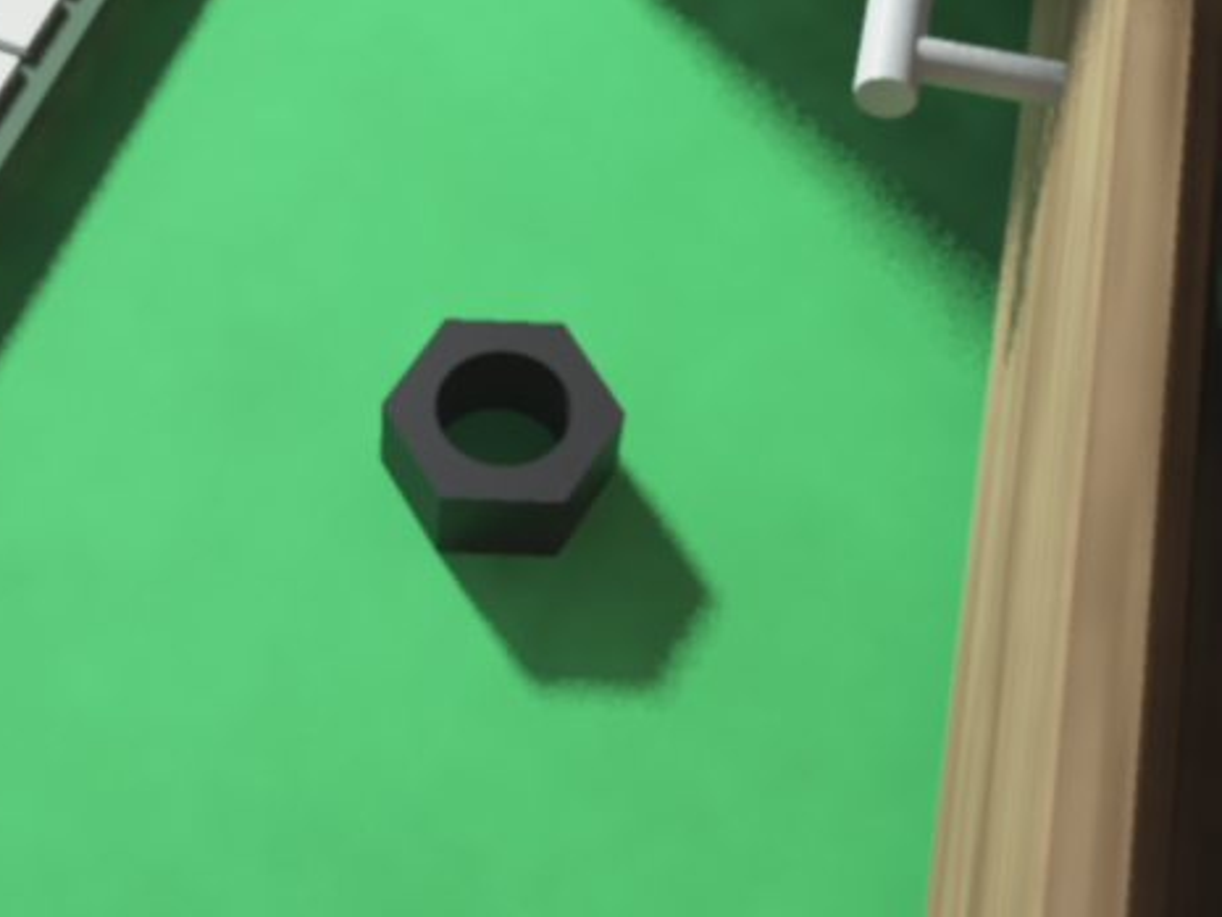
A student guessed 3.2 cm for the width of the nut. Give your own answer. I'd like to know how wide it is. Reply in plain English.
4.3 cm, roughly.

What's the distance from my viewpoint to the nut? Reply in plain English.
Approximately 48.8 cm.

